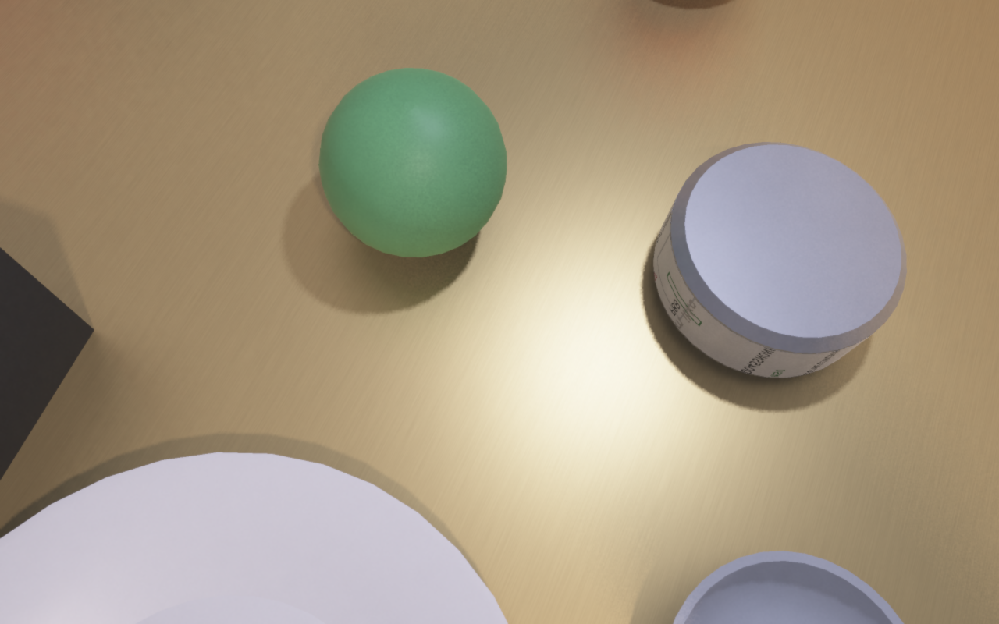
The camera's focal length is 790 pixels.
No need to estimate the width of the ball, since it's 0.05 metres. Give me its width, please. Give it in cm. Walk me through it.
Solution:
Physical span ≈ 5.0 cm (given)
Answer: 5.0 cm
